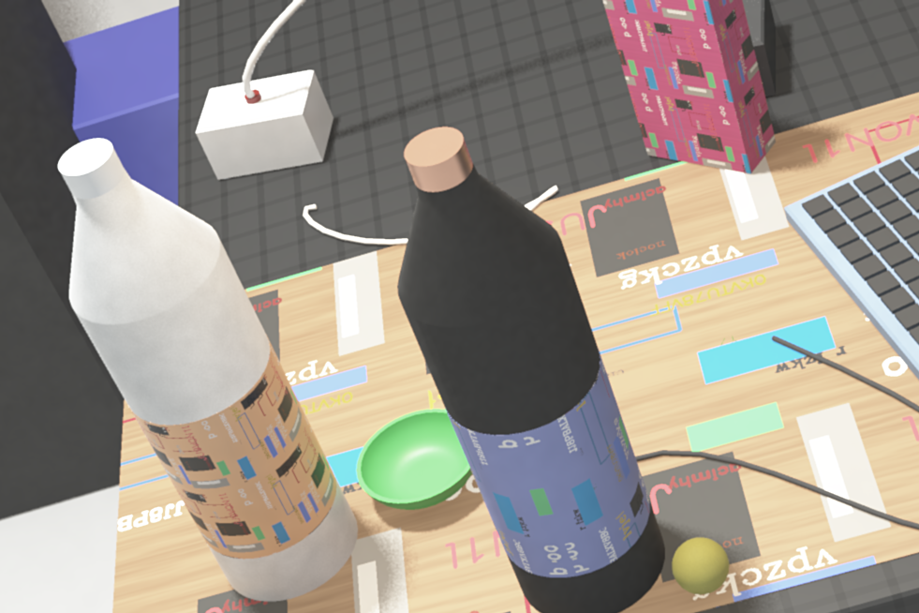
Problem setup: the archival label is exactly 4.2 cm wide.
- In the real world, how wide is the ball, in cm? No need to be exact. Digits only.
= 3
